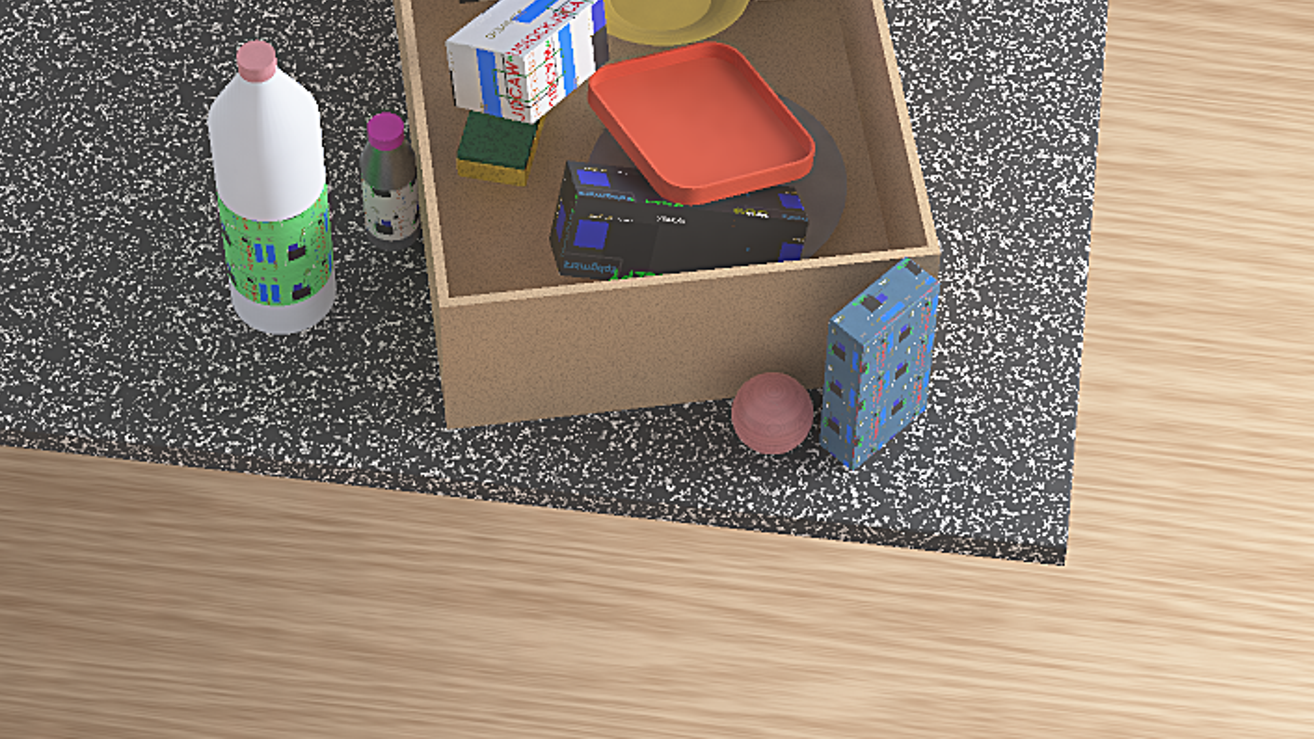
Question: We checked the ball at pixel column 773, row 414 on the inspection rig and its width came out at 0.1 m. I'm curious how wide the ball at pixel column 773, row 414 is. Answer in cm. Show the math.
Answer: Actual span = 10.0 cm (your figure)
So the width is 10.0 cm.
